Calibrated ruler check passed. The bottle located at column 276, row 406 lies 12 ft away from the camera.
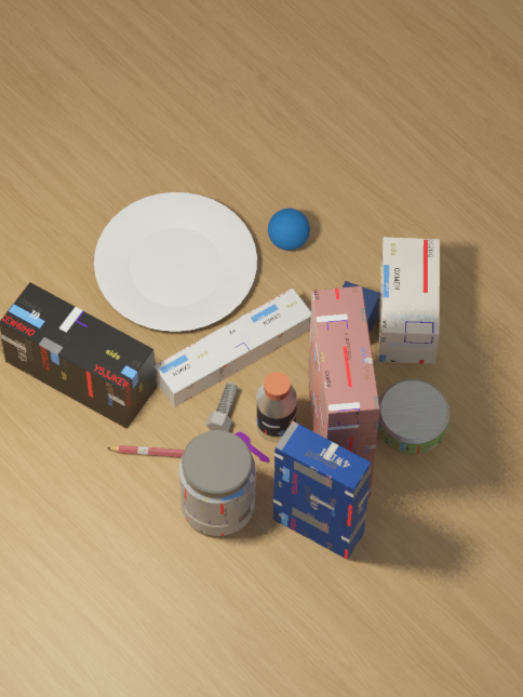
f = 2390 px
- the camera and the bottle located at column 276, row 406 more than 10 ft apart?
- Yep
